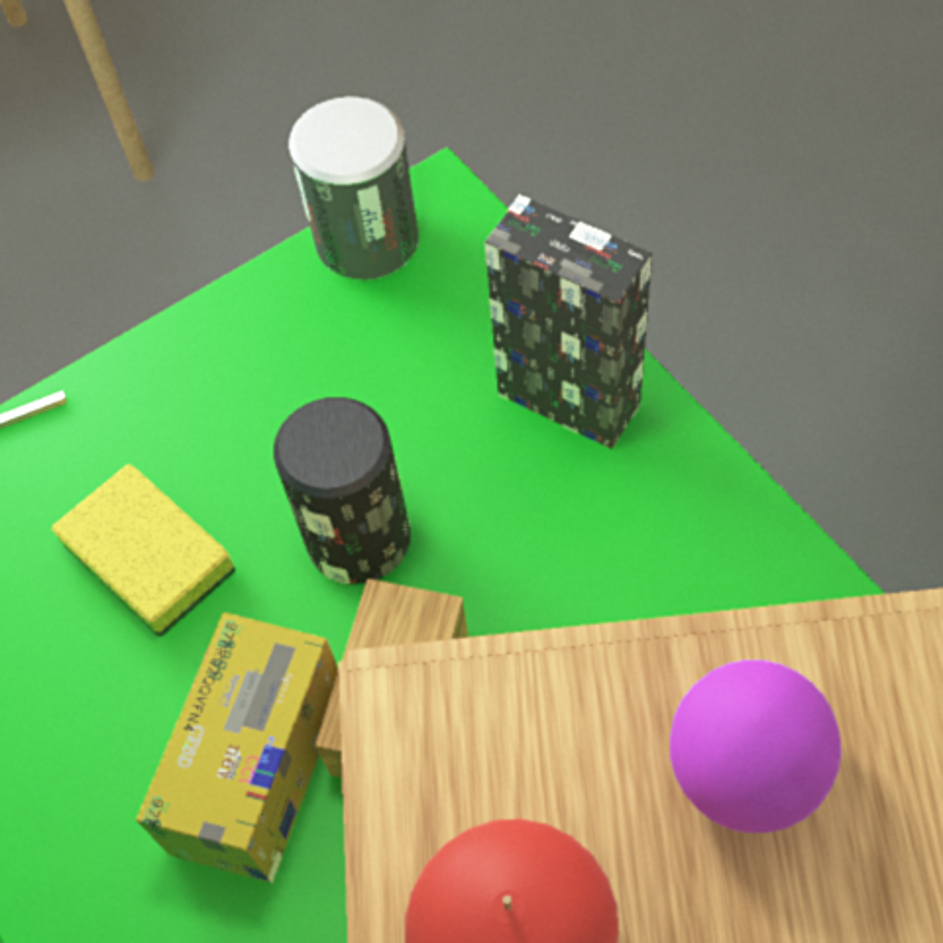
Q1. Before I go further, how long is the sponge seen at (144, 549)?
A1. 9.8 cm.

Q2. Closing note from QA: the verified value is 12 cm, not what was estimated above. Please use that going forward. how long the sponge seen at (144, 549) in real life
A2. 12 cm.

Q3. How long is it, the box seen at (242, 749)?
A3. 16.7 cm.

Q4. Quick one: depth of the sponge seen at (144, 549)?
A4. 107.2 cm.

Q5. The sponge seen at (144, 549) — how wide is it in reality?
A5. 7.6 cm.

